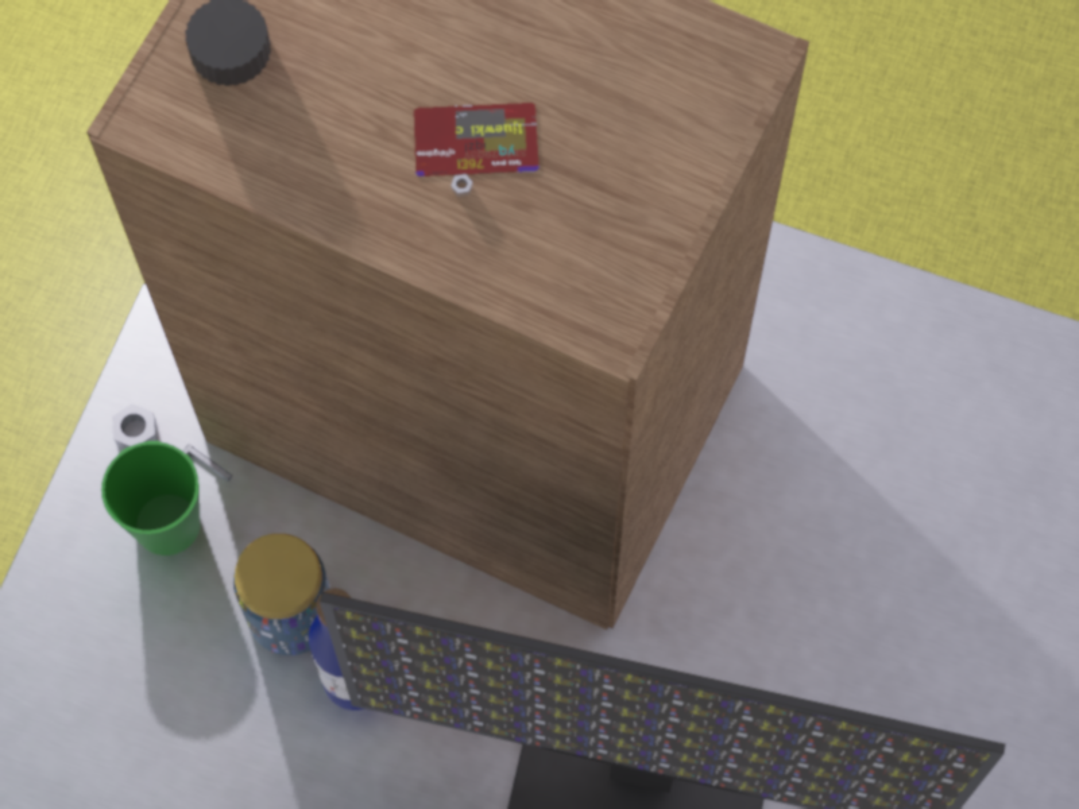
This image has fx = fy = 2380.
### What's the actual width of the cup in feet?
0.4 ft

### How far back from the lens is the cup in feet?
7.3 ft

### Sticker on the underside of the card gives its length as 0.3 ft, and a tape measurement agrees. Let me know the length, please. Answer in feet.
0.3 ft

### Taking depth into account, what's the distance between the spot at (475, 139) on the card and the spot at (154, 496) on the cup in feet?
2.4 ft

